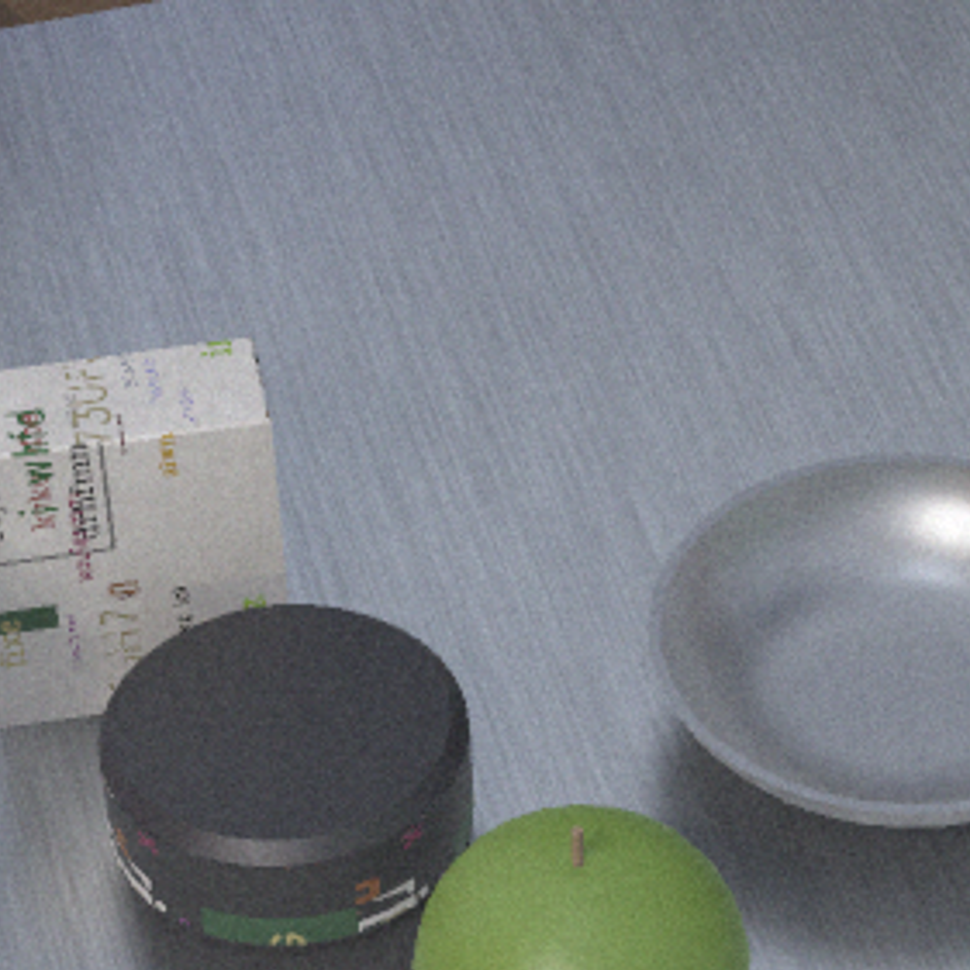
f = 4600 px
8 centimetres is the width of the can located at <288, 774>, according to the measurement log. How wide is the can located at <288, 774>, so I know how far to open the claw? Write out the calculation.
True size ≈ 8.0 cm (your figure)
No estimate is needed, so the answer is 8.0 cm.
